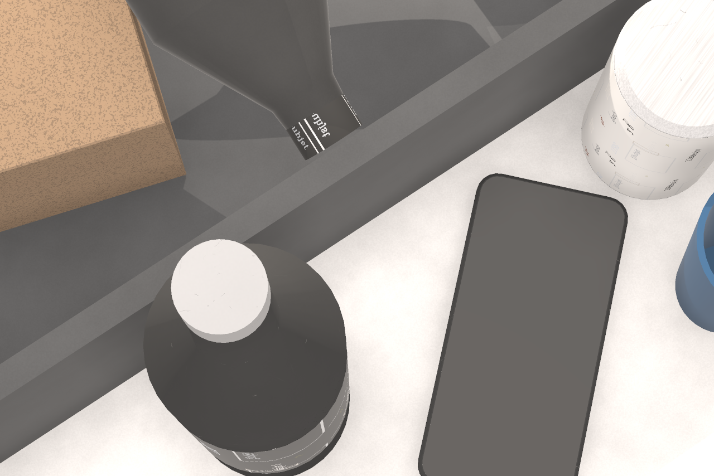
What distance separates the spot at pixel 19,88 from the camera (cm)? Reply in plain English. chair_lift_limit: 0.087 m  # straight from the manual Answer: 75.7 centimetres.
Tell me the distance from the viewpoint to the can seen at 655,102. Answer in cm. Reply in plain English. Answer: About 72.9 centimetres from the camera.
